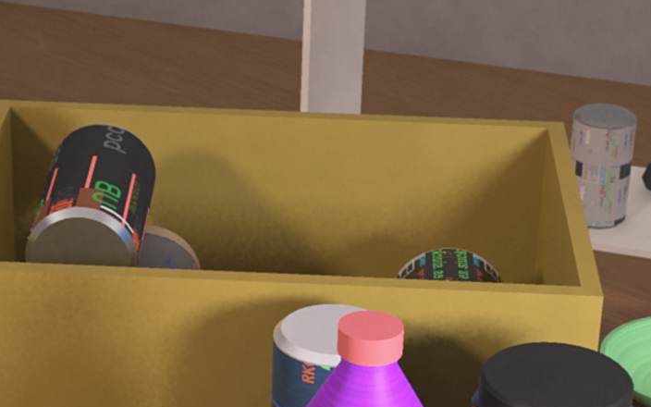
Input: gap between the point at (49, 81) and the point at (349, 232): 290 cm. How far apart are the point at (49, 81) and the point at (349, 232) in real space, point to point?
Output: 290 cm.
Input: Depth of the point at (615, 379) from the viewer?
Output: 100.1 cm.
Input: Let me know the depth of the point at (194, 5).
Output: 451.4 cm.
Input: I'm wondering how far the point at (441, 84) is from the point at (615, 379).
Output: 326.7 cm.
